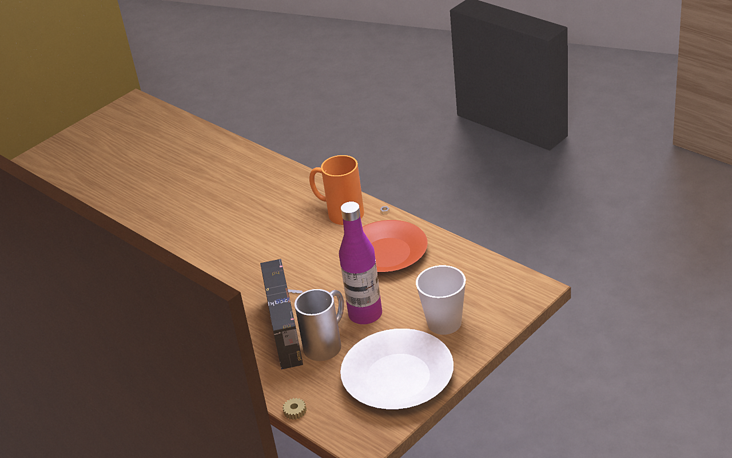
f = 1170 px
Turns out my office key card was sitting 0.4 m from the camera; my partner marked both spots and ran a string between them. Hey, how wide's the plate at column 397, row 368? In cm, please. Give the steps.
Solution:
Distance ≈ 190.0 cm
Edges: (341, 368), (453, 368)
Size in pixels = 453 − 341 = 112 px
Actual size = distance × size in pixels ÷ focal length = 190.0 × 112 ÷ 1170 = 18.2 cm
